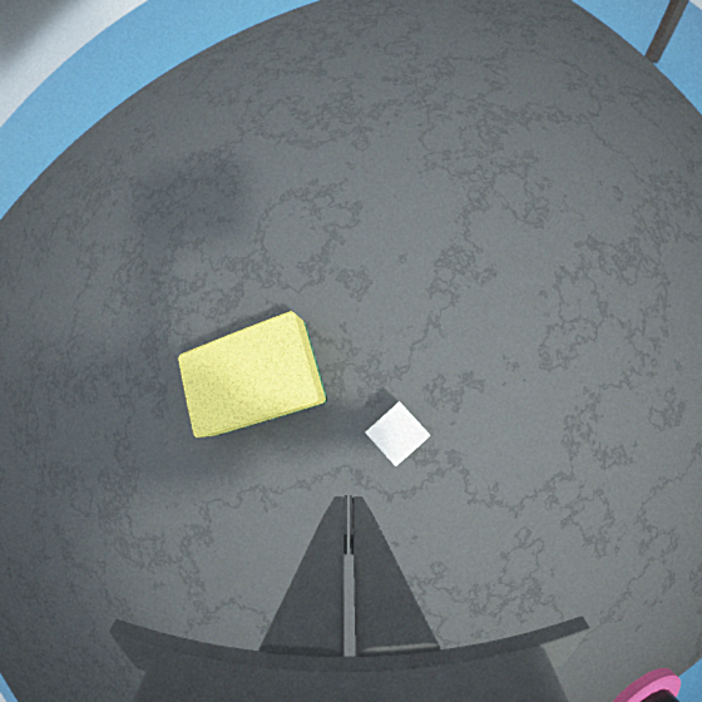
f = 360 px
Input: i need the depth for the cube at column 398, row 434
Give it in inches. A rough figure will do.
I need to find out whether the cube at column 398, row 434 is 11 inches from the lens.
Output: 9 inches
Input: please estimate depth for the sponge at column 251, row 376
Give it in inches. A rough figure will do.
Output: 10 inches
